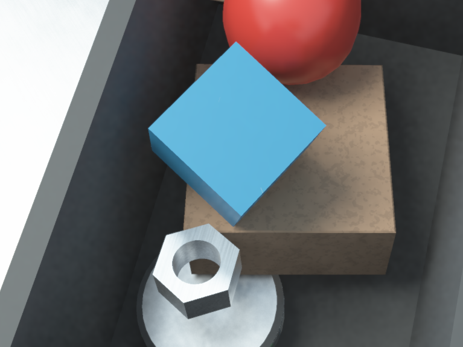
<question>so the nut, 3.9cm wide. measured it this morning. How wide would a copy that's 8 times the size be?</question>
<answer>31.2cm</answer>
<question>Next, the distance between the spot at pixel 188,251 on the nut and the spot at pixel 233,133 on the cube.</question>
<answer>About 7.1cm</answer>
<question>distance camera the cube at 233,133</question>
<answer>About 35.6cm</answer>
